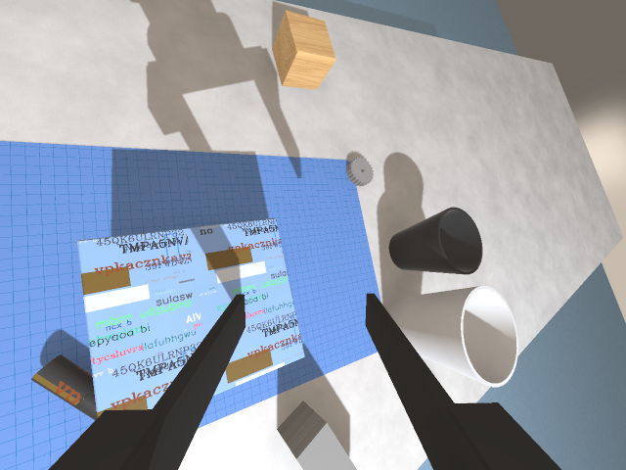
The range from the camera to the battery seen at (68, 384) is 170 millimeters.
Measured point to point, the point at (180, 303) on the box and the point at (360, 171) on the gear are 268 millimeters apart.
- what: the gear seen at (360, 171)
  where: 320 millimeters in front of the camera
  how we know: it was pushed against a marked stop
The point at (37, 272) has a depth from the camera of 176 millimeters.
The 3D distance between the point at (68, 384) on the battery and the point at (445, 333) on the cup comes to 281 millimeters.
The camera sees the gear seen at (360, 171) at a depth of 320 millimeters.
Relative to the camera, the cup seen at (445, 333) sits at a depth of 218 millimeters.
